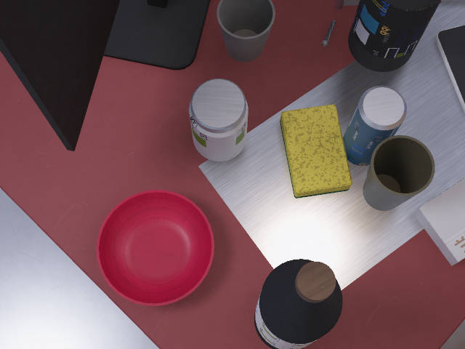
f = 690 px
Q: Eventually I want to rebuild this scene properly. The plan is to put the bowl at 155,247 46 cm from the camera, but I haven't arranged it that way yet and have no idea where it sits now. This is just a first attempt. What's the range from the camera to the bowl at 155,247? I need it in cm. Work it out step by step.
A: Physical size ≈ 13.7 cm
Edges: (113, 289), (196, 206)
Size in the image = √((196 - 113)² + (289 - 206)²) = 117 px
Distance = focal length · physical size / size in the image = 690 · 13.7 / 117 = 80.8 cm
